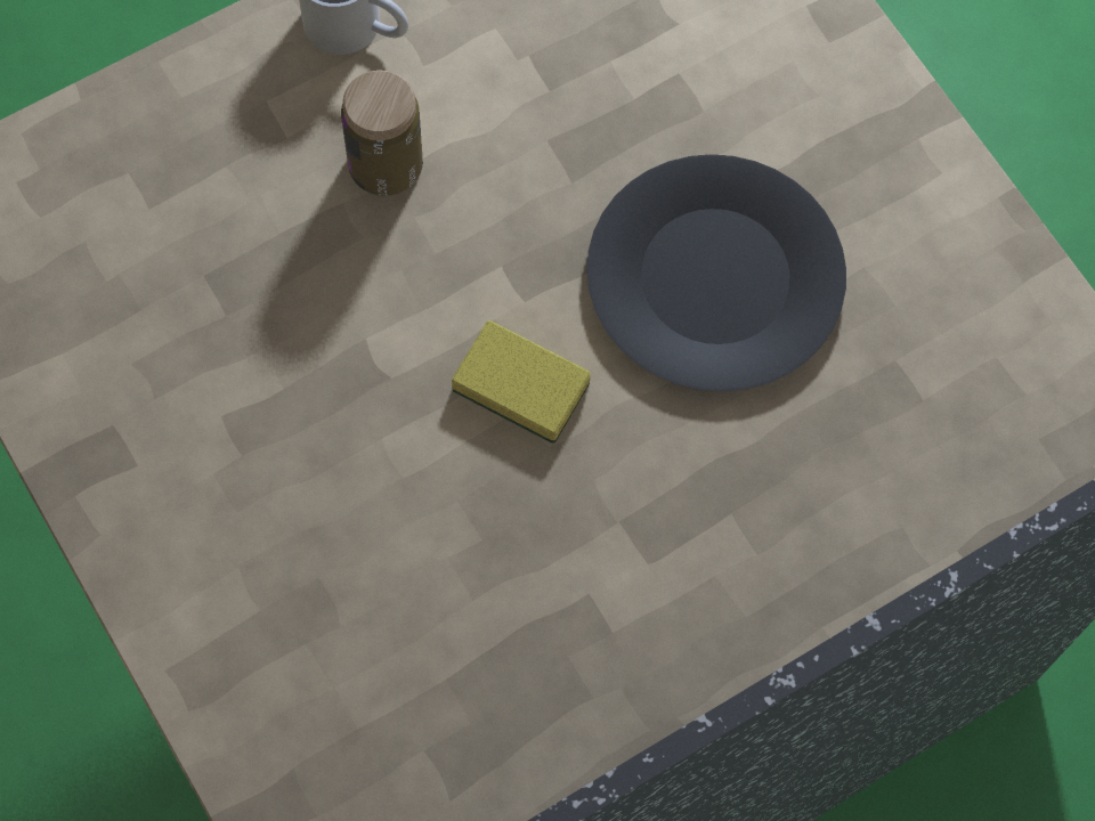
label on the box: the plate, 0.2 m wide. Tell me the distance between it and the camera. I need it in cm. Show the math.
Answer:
Actual size = 20.0 cm (from the question)
Edges: (586, 272), (845, 272)
Apparent size = 845 - 586 = 259 px
Focal length ≈ 2200 px
Depth = focal length × actual size / apparent size = 2200 × 20.0 / 259 = 169.9 cm
